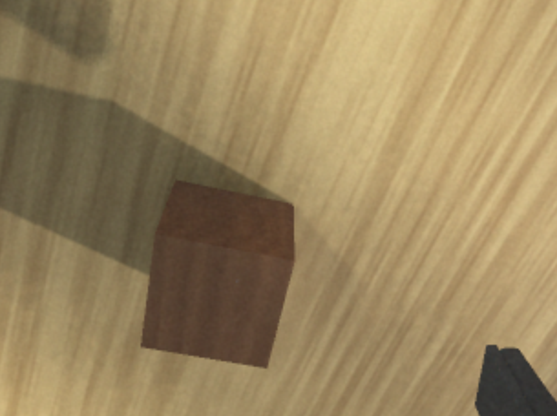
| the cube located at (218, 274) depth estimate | 0.158 m |
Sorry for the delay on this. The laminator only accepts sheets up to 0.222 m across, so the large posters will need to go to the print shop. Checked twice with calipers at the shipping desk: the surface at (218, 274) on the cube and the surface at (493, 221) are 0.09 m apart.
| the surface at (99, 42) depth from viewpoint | 0.182 m |
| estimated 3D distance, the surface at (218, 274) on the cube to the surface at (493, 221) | 0.09 m |
